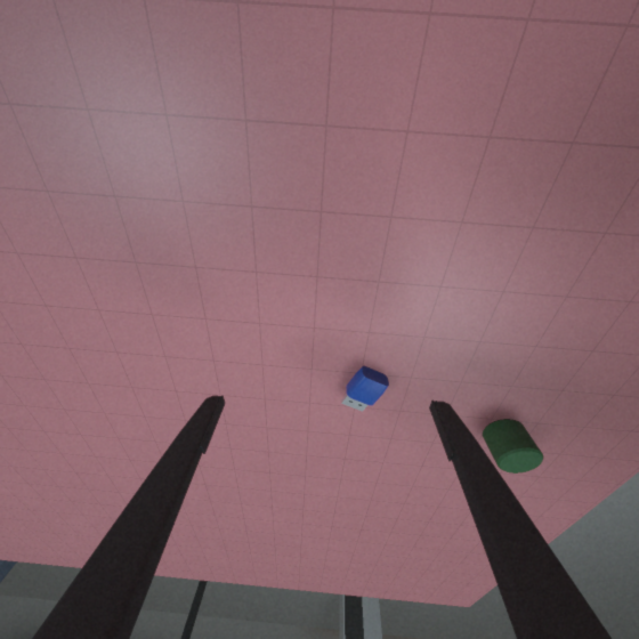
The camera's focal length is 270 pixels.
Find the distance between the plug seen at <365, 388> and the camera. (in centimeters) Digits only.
14.5
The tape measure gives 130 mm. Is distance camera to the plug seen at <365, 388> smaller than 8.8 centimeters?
nope
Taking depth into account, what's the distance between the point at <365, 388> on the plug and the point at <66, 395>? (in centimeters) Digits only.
17.6
